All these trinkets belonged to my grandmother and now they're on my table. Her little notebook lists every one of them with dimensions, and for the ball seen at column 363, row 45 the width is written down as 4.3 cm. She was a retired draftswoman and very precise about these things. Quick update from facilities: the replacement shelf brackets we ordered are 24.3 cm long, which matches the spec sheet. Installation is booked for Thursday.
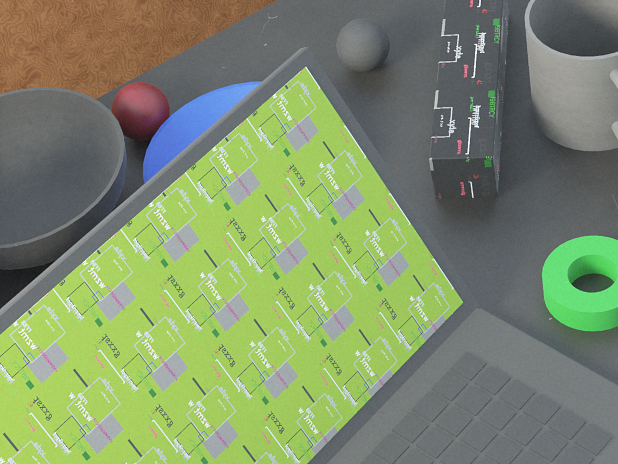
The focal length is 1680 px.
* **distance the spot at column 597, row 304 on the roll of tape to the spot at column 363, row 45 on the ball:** 32.2 cm
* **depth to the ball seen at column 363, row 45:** 136.2 cm
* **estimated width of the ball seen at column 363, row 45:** 4.3 cm
